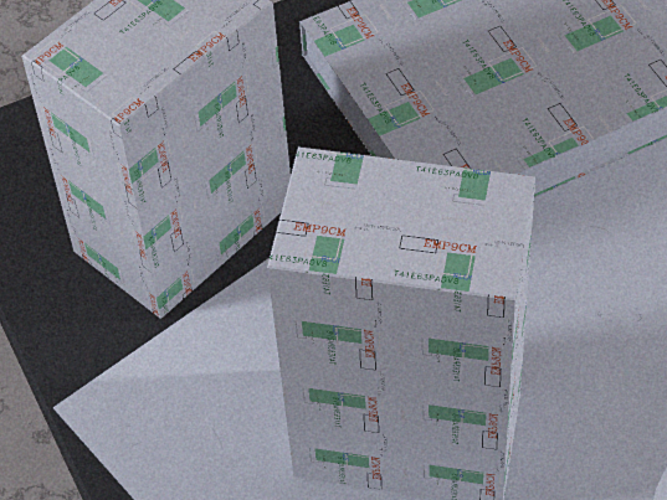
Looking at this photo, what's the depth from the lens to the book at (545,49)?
101.5 centimeters

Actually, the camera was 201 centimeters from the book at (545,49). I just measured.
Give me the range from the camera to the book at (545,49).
201 centimeters

